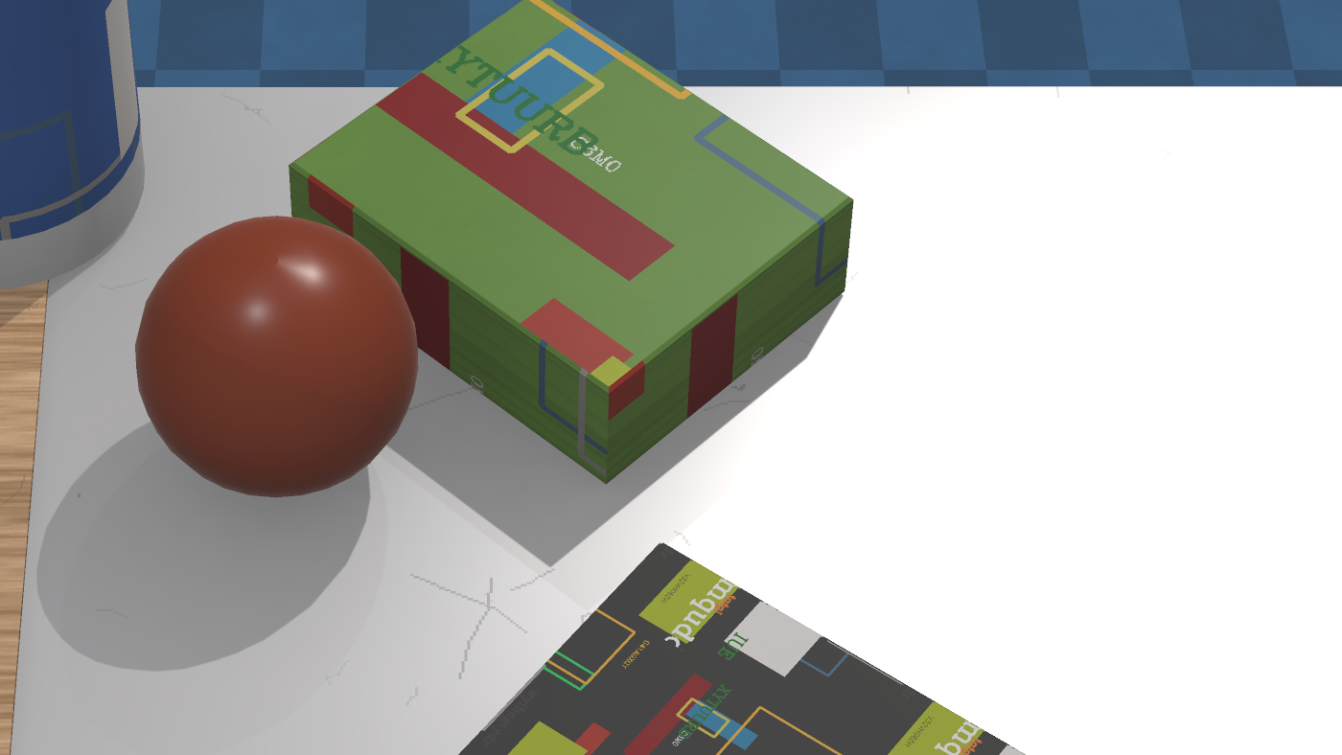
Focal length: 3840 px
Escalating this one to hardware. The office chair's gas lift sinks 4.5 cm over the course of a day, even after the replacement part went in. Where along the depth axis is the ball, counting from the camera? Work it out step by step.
Actual span: about 5.6 cm
Edges: (136, 356), (417, 356)
Span in pixels = 417 - 136 = 281 px
Depth = focal length * actual span / span in pixels = 3840 * 5.6 / 281 = 76.5 cm
